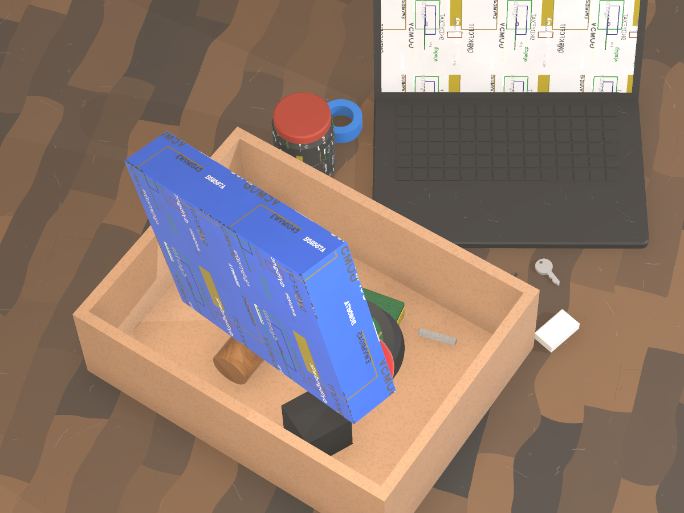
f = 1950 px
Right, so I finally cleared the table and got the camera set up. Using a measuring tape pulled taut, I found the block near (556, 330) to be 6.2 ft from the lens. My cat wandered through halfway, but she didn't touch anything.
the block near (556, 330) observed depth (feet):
6.2
